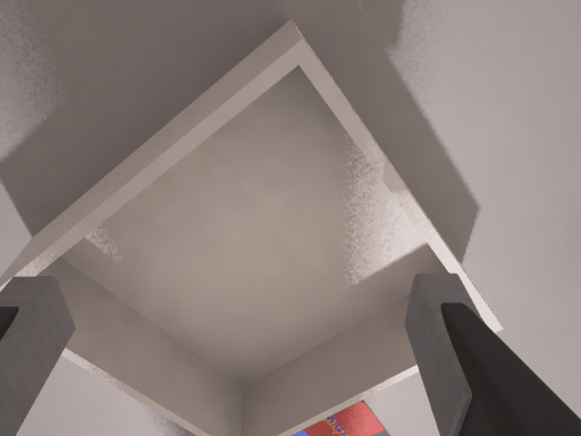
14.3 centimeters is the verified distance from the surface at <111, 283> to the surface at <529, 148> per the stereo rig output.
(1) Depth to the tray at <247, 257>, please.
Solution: 14.1 centimeters
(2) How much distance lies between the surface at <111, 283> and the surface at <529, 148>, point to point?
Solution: 14.3 centimeters
